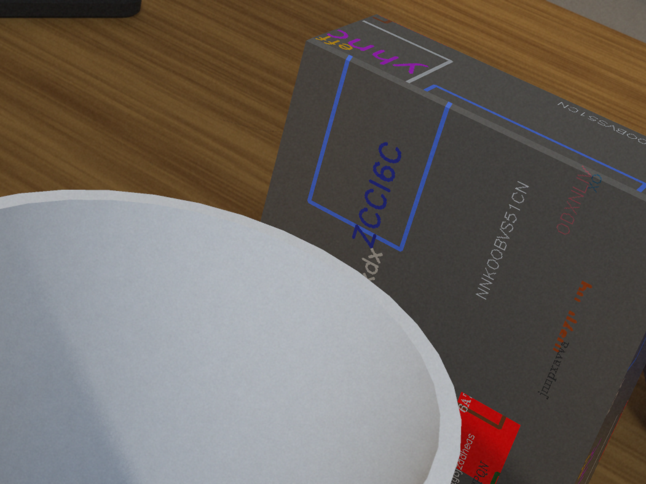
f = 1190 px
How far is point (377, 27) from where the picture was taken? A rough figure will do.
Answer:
around 24 cm
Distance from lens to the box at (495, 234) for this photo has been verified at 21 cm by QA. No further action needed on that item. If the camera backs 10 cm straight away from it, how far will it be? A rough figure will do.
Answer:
31 cm
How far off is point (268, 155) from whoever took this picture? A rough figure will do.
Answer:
around 37 cm
